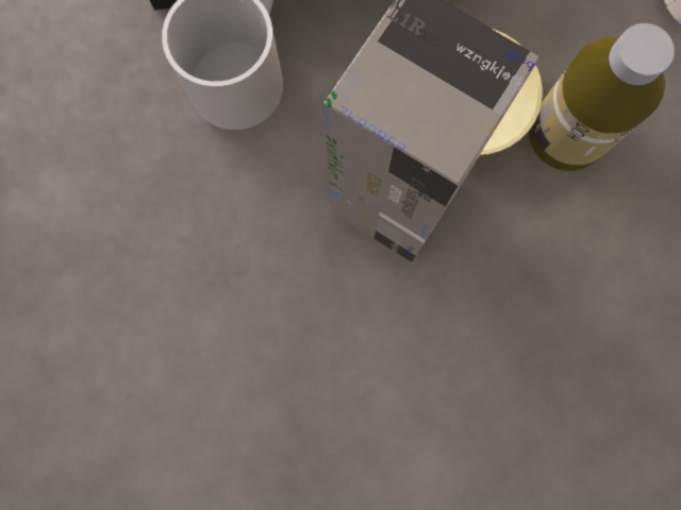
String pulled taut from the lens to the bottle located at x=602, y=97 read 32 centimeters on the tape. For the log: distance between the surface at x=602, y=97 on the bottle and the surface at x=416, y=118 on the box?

I get 13 centimeters.

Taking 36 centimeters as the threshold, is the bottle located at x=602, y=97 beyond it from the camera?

No

